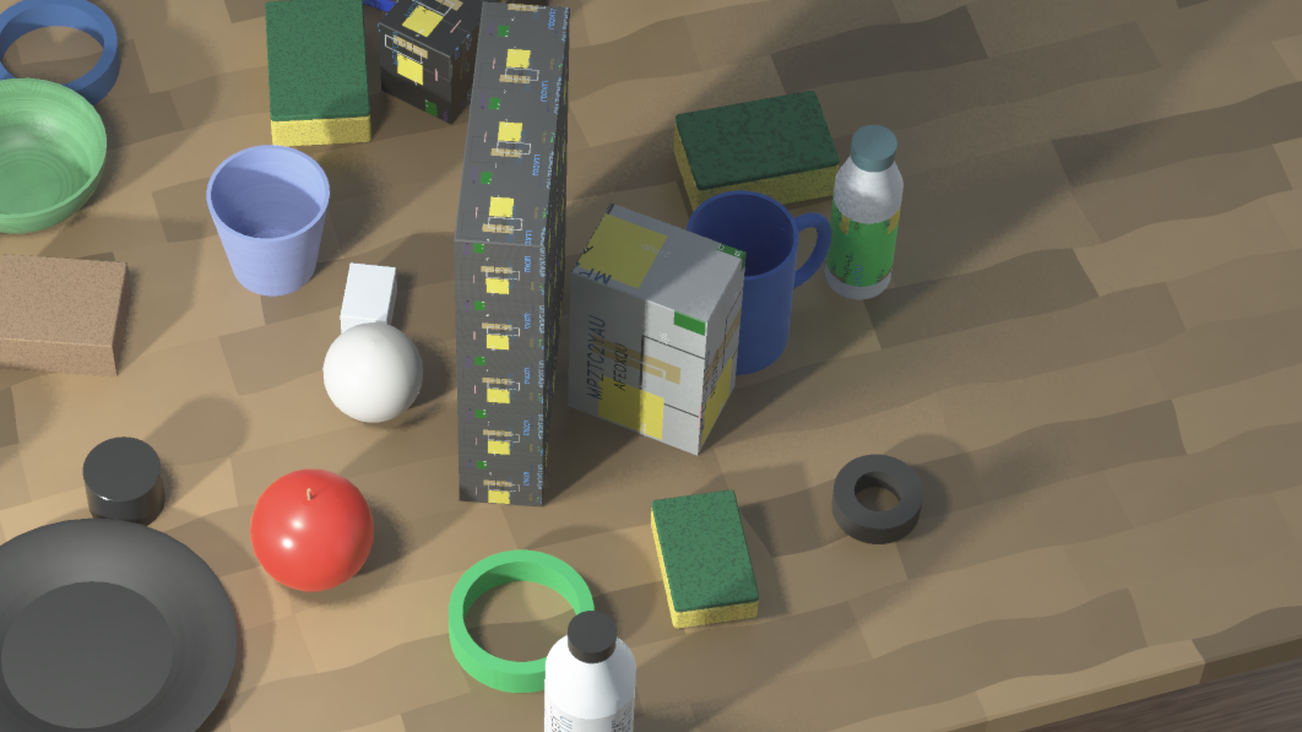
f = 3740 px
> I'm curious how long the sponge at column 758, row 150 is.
0.11 m
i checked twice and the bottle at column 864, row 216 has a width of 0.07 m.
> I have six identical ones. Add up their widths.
0.42 m
